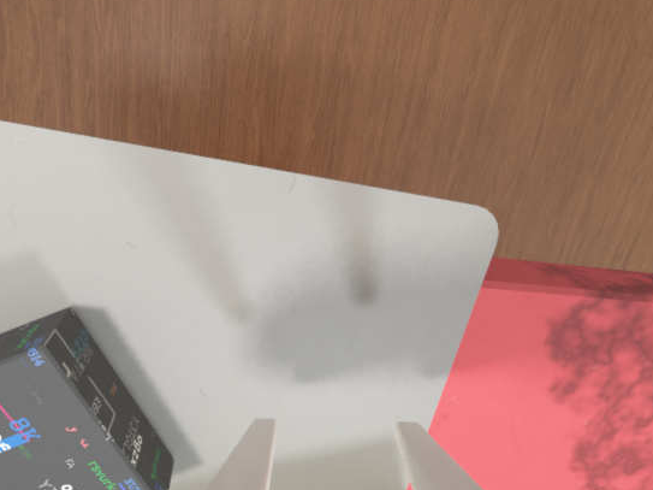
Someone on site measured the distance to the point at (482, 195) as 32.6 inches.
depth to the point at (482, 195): 32.6 inches
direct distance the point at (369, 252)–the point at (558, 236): 34.9 inches
